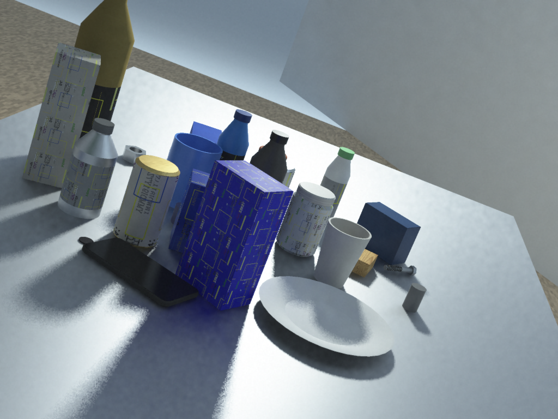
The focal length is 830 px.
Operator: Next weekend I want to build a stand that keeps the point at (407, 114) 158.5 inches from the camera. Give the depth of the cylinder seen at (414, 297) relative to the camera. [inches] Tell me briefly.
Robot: 52.3 inches.
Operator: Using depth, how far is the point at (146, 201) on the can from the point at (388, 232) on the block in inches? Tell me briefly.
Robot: I'd say 20.2 inches.
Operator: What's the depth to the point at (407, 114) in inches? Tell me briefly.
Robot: It's roughly 209.7 inches from the lens.
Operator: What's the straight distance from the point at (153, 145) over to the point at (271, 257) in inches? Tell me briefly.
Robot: Around 17.4 inches, point to point.
